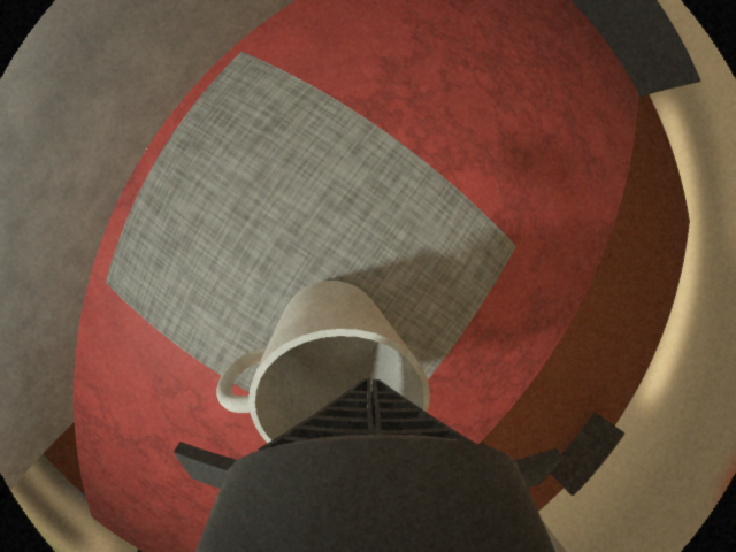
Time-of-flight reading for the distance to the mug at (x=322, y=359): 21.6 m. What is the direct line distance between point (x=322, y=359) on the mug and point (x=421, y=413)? 14.7 centimetres
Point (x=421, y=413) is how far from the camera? 8.3 centimetres
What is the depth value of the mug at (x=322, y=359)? About 21.6 centimetres, going by the photo. Is 21.6 m a typo?
